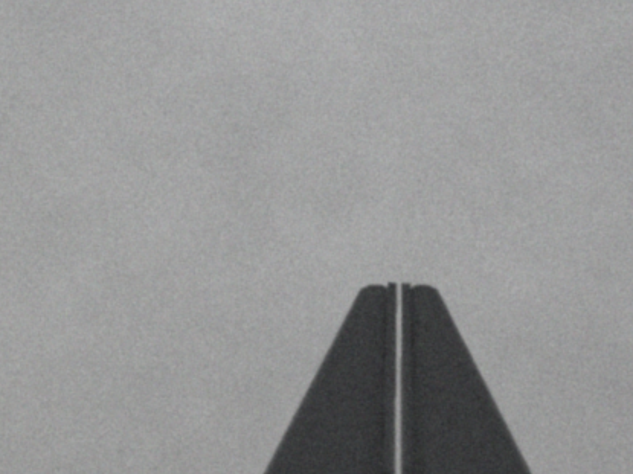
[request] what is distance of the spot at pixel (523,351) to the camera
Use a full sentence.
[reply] The depth of the spot at pixel (523,351) is 0.16 metres.
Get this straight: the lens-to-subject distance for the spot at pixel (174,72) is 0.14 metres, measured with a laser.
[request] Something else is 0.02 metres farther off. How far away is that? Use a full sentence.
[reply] That would be 0.16 metres.
